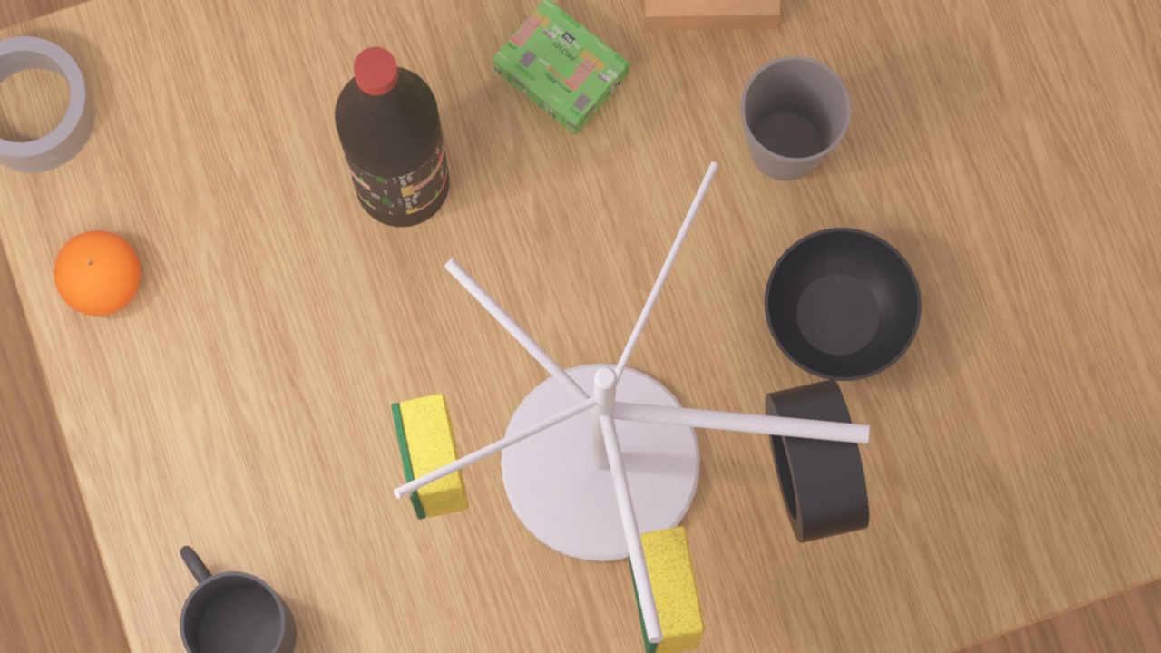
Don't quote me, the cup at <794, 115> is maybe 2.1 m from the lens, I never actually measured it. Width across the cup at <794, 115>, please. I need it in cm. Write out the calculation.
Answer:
Distance from the camera ≈ 208.4 cm
Edges: (750, 154), (833, 71)
Size in pixels = sqrt((833 - 750)^2 + (154 - 71)^2) = 117 px
Focal length ≈ 2700 px
Real size = distance from the camera * size in pixels / focal length = 208.4 * 117 / 2700 = 9.0 cm
